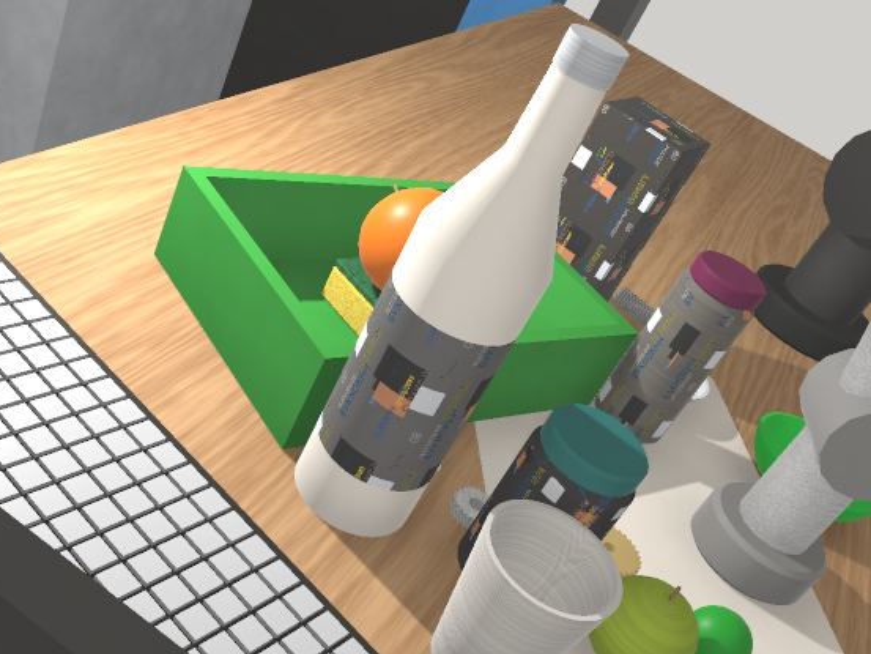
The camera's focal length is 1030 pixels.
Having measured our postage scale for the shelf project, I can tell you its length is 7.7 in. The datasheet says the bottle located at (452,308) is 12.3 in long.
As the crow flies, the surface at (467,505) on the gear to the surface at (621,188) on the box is 12.7 in.
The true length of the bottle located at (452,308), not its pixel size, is 12.3 in.
